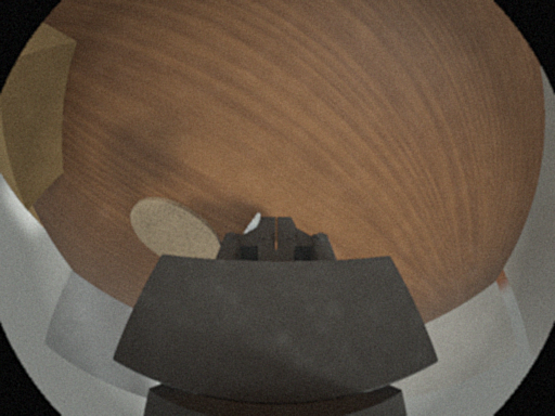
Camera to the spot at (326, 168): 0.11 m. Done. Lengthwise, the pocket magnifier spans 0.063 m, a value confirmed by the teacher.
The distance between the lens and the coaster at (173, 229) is 0.148 m.
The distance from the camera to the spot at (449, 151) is 0.091 m.
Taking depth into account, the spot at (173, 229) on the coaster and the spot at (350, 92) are 0.167 m apart.
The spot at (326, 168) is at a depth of 0.11 m.
